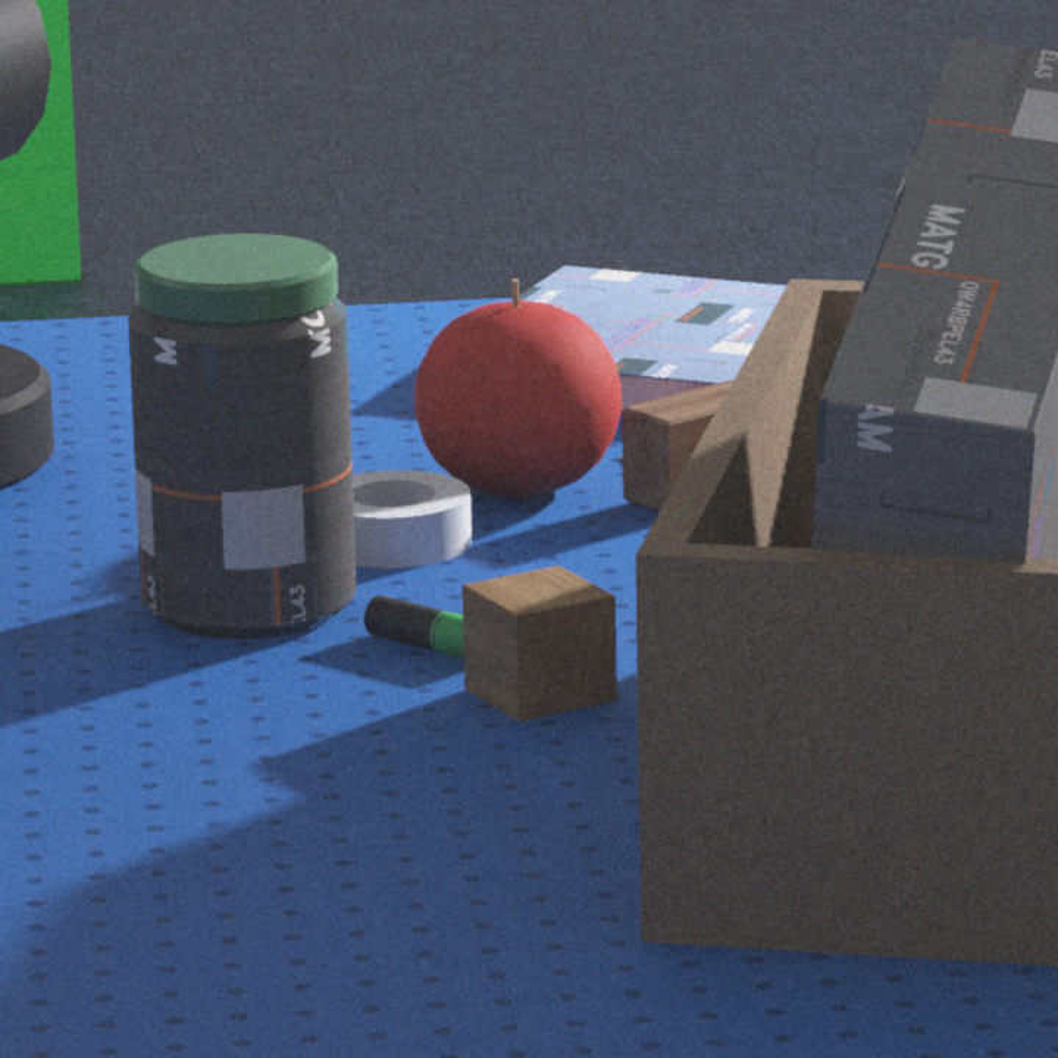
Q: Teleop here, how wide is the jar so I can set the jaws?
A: 0.07 m
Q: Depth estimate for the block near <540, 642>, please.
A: 1.71 m
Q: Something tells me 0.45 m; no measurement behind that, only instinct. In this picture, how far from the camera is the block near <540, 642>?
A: 1.71 m
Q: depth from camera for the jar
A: 1.77 m
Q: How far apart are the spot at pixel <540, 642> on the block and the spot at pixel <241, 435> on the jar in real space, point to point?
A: 0.14 m
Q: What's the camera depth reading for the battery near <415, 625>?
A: 1.77 m
